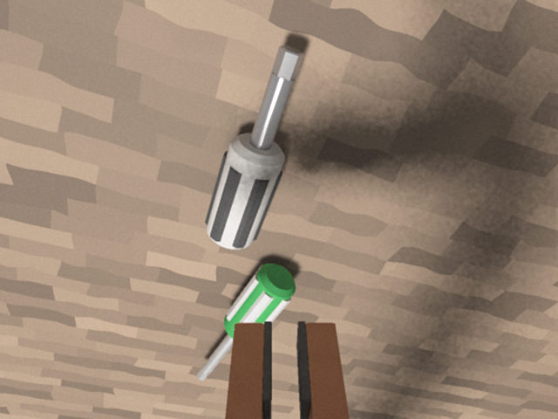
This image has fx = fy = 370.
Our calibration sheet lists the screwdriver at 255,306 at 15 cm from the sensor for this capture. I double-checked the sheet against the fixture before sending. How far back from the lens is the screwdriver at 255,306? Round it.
15 cm.
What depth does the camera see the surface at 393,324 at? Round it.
19 cm.
